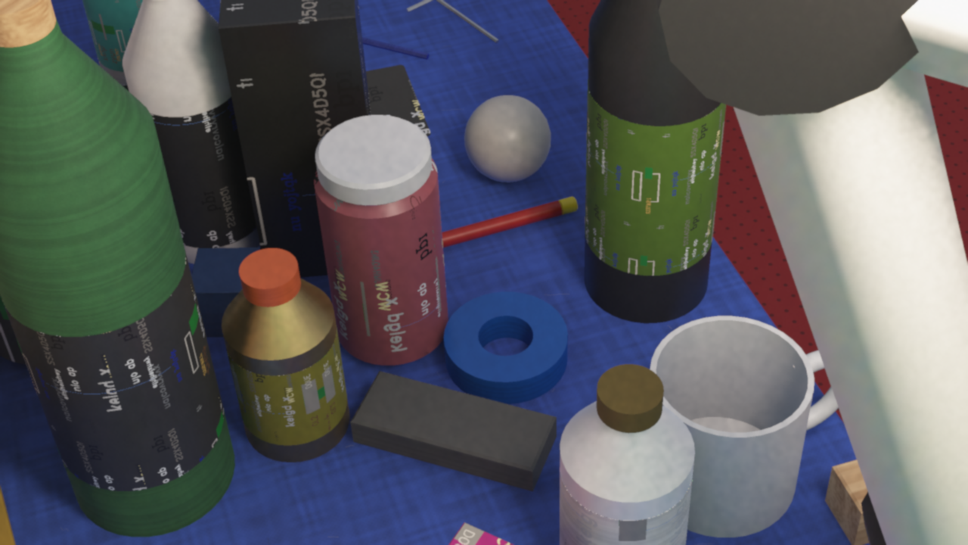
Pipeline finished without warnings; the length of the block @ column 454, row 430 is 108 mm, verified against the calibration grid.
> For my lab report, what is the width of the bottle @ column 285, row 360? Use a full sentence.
The bottle @ column 285, row 360 has a width of 57 mm.
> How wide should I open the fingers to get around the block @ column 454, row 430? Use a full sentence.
The width of the block @ column 454, row 430 is 43 mm.
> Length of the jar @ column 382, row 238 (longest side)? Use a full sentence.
The true length of the jar @ column 382, row 238, not its pixel size, is 147 mm.
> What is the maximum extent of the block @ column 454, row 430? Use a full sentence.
The span of the block @ column 454, row 430 along its longest direction is 108 mm.
